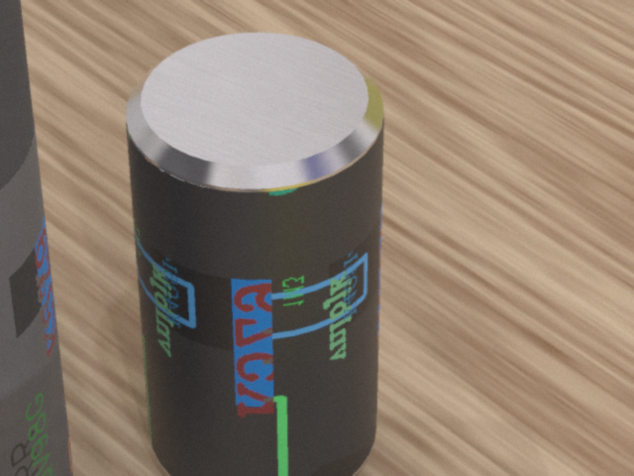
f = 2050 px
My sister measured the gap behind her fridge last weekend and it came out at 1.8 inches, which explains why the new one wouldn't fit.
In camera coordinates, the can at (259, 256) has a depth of 20.2 inches.
